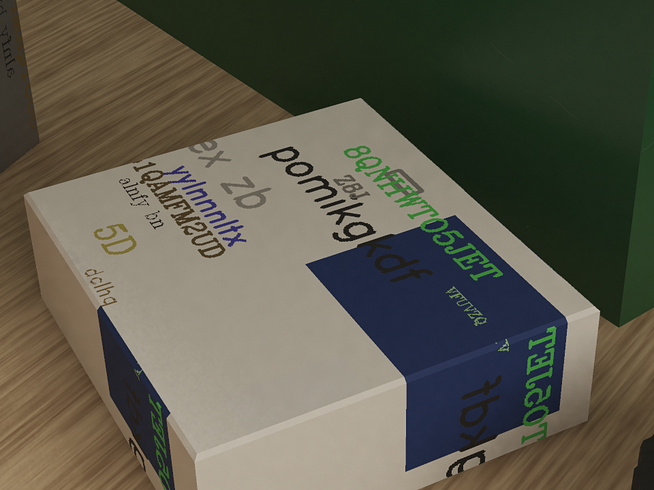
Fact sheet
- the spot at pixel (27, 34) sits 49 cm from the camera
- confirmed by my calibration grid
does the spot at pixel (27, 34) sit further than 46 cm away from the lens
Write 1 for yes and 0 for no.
1
